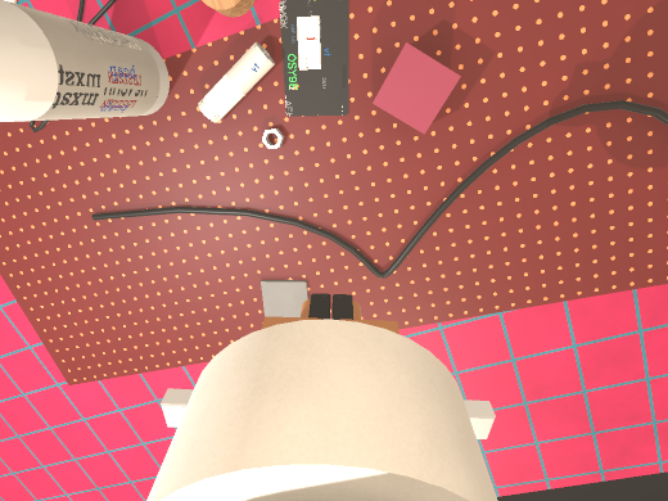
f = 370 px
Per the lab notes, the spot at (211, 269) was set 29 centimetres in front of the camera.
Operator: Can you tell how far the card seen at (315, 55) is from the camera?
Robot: Depth: 22.5 centimetres.
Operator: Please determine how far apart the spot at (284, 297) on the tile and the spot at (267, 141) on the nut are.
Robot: Straight line: 11.9 centimetres.
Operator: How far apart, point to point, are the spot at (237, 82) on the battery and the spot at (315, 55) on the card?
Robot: Straight line: 5.1 centimetres.
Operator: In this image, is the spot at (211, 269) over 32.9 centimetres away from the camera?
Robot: No.
